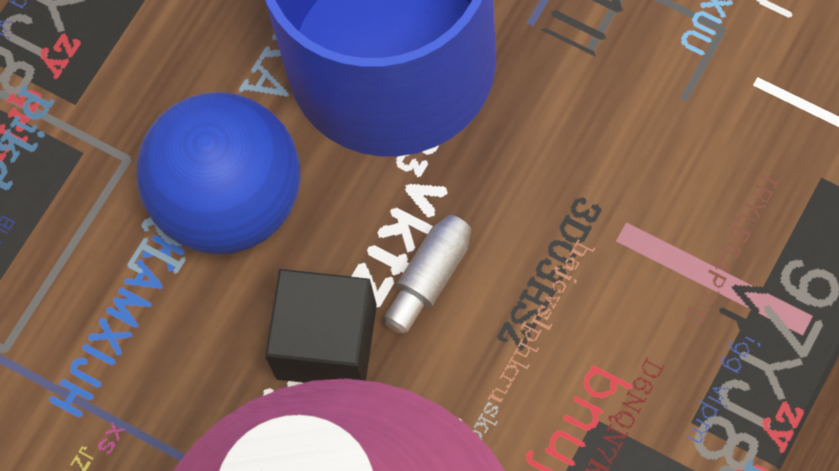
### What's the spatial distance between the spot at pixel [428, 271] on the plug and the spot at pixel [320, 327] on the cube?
0.047 meters

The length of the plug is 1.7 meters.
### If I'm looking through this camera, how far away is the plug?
0.697 meters

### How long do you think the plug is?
1.7 meters can't be right. It looks like about 0.047 meters.

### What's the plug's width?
0.015 meters

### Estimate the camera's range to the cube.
0.673 meters

